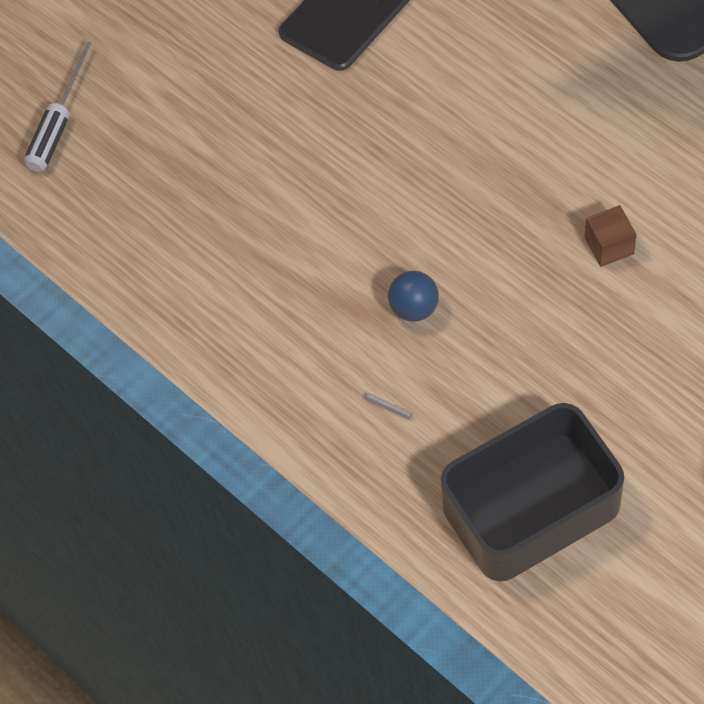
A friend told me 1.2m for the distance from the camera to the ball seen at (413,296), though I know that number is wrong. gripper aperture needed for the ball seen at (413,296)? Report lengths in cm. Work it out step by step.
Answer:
Distance from the camera ≈ 139.4 cm
Edges: (391, 285), (436, 307)
Size in pixels = √((436 − 391)² + (307 − 285)²) = 50 px
Focal length ≈ 1810 px
True size = distance from the camera × size in pixels / focal length = 139.4 × 50 / 1810 = 3.9 cm
